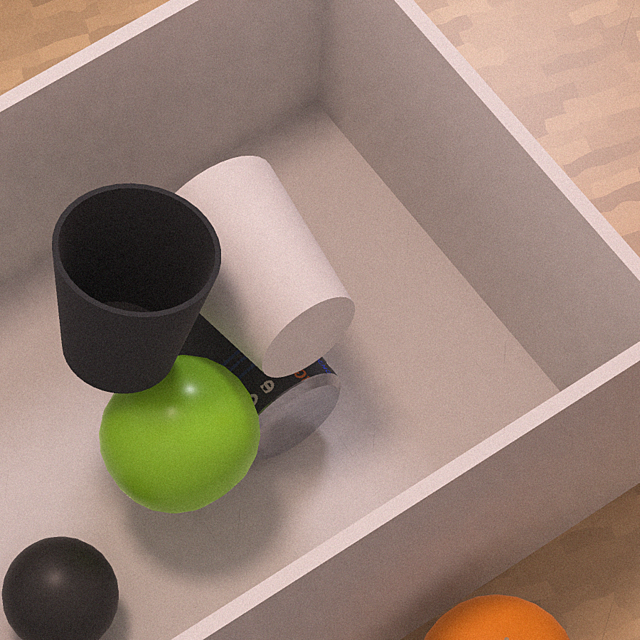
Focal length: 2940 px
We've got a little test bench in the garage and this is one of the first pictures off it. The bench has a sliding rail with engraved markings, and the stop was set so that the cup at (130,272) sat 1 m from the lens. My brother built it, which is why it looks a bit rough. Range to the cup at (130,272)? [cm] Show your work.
Depth = 100.0 cm (from the question)
There's nothing to calculate: the depth is 100.0 cm.
